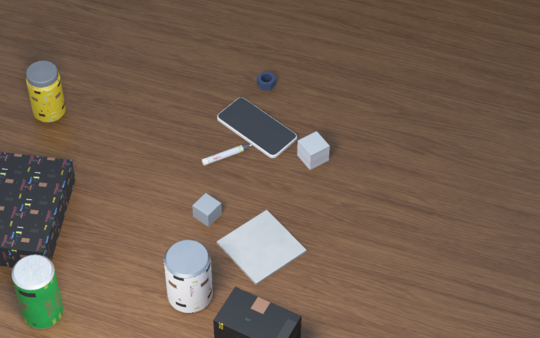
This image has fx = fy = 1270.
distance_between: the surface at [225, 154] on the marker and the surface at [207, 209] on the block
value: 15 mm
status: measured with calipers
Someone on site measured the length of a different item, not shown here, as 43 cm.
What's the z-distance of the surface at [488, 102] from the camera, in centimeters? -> Its depth is about 236 cm.
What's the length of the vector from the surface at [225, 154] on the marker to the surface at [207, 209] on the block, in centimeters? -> Roughly 15 cm. The 15 mm figure must have the wrong number or unit.
